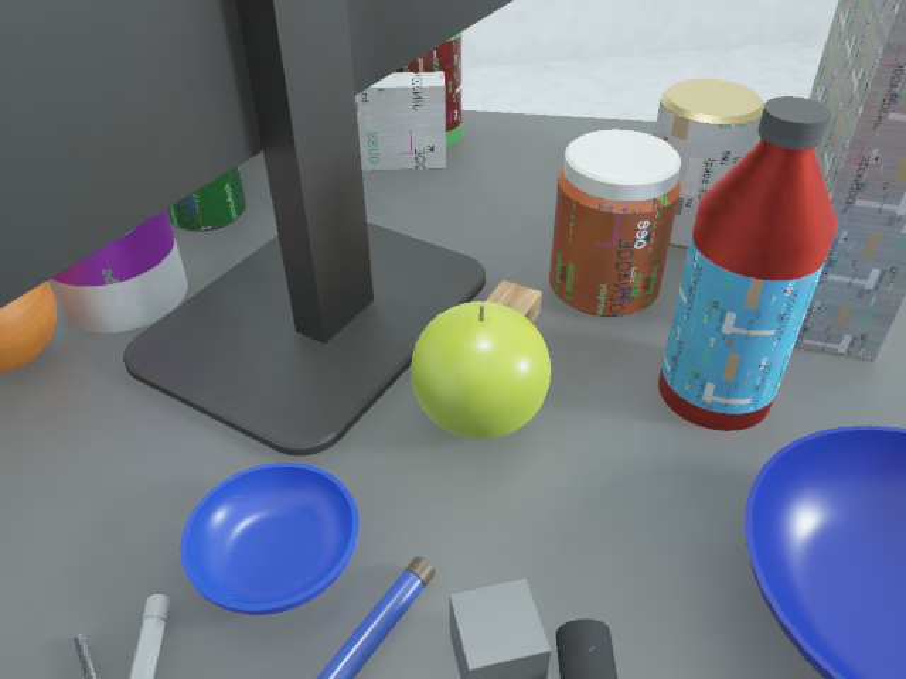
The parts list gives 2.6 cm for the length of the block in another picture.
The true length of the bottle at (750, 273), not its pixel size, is 19 cm.
